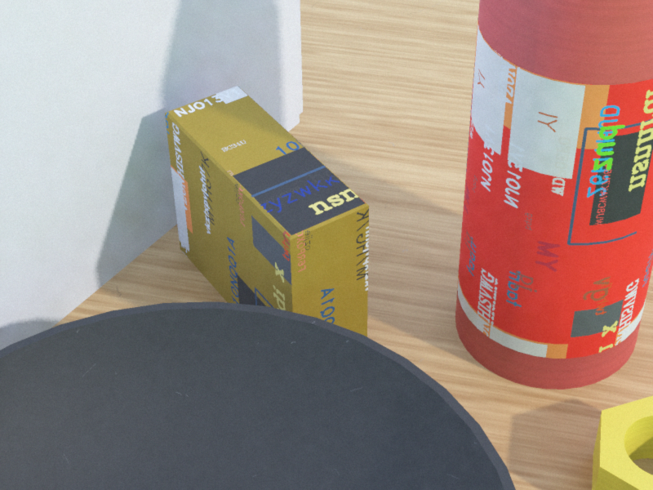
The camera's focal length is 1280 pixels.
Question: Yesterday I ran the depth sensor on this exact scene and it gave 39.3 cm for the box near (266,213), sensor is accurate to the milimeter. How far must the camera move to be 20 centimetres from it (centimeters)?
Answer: 19.3 centimetres.

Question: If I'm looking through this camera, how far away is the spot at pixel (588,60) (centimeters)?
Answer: Approximately 33.8 centimetres.

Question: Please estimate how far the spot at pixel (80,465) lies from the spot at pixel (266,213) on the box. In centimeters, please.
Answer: Approximately 9.4 centimetres.

